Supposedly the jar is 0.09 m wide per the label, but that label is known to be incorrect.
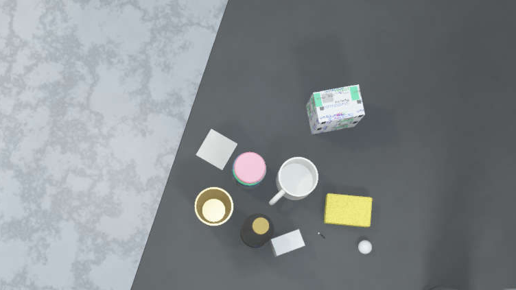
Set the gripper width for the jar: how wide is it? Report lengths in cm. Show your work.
Distance ≈ 191.8 cm
Edges: (232, 170), (265, 170)
Size in the image = 265 - 232 = 33 px
Focal length ≈ 970 px
Physical size = distance × size in the image / focal length = 191.8 × 33 / 970 = 6.5 cm
